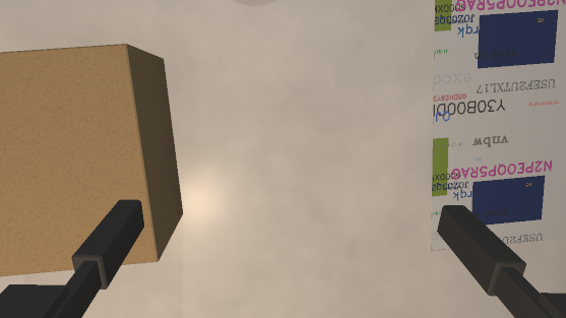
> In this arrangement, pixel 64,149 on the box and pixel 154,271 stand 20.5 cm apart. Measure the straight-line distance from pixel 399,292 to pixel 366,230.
I get 9.5 cm.
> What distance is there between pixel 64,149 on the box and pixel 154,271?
20.5 cm, going by the figure you gave.
